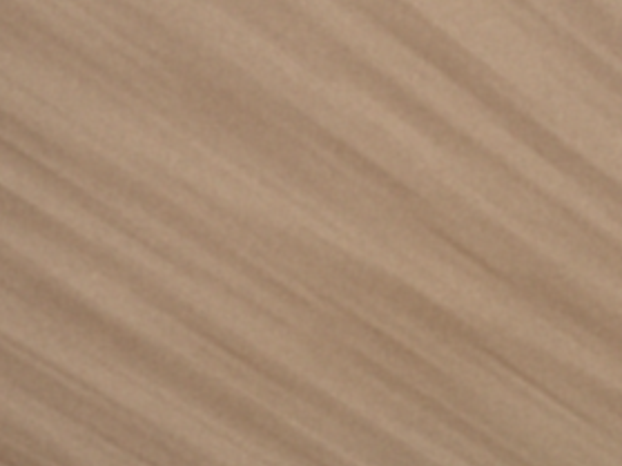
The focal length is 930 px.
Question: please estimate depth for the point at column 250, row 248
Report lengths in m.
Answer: Approx. 0.135 metres

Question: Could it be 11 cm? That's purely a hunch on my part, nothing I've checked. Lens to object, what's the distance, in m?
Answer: Approx. 0.135 metres

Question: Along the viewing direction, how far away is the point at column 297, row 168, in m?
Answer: Approx. 0.131 metres

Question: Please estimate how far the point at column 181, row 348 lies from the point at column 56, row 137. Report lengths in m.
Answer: Approx. 0.035 metres

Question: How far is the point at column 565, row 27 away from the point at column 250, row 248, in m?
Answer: Approx. 0.053 metres

